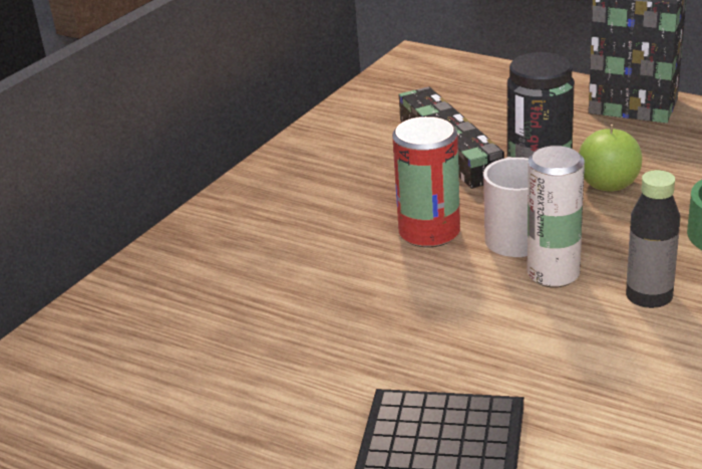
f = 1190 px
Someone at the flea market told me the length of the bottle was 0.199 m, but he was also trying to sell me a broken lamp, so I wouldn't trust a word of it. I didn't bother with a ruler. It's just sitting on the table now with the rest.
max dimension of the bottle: 0.136 m
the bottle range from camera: 1.111 m
